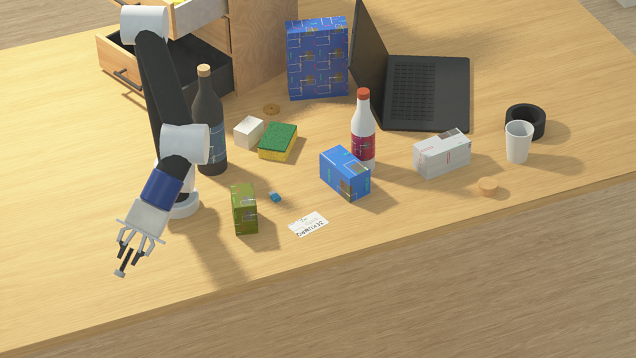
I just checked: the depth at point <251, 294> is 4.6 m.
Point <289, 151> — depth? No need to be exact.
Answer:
3.8 m
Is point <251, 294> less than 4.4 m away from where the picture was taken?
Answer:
no
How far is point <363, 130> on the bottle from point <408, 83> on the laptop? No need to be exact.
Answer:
0.5 m
